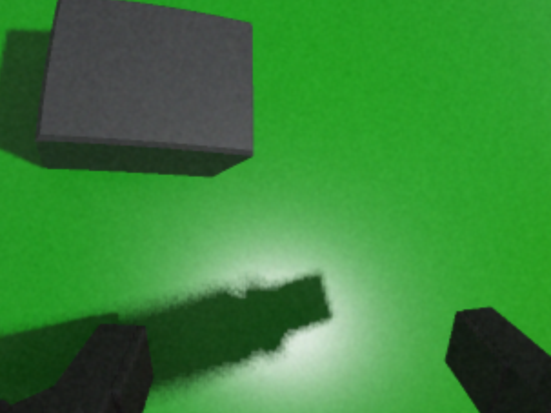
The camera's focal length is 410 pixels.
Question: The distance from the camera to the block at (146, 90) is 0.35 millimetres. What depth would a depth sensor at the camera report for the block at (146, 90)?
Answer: It looks closer to 70 millimetres, so I'd double-check that 0.35 millimetres.

